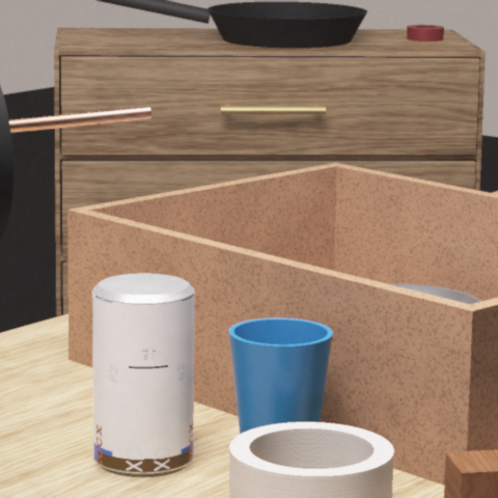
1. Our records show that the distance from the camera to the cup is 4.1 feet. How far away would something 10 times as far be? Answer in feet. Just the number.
41
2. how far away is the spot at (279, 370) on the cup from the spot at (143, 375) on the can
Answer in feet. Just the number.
0.3
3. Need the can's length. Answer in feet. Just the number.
0.4
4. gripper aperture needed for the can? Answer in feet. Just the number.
0.2
